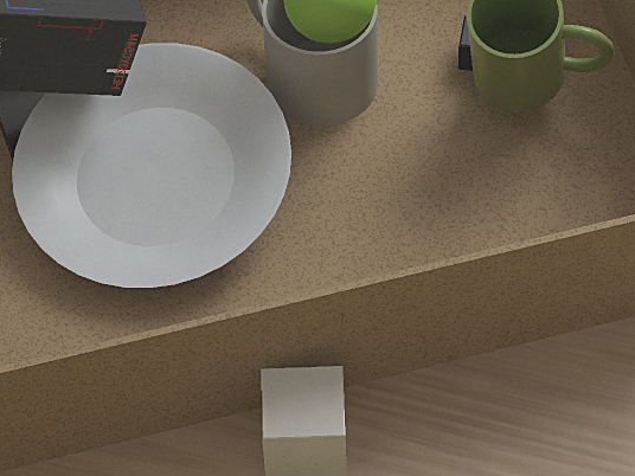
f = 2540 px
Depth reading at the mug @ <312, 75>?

1.83 m

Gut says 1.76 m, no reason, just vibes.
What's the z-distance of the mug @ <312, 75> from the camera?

1.83 m

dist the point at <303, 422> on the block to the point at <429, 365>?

0.13 m

